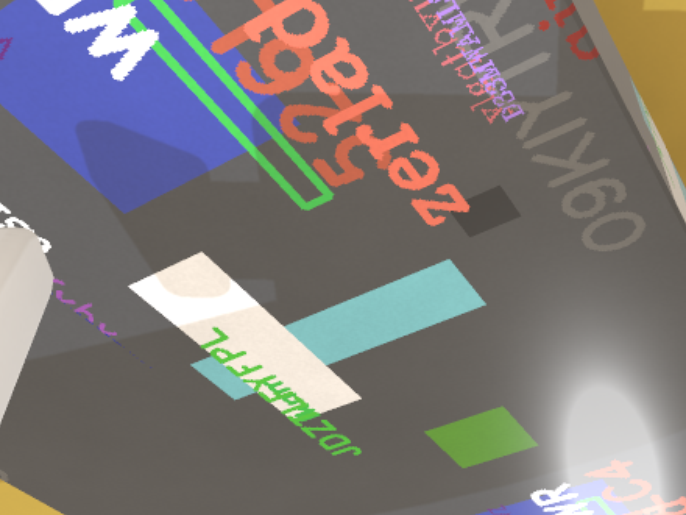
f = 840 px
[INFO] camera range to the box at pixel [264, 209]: 143 mm.
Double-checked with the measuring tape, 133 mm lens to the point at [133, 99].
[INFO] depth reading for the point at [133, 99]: 133 mm.
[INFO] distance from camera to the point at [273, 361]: 179 mm.
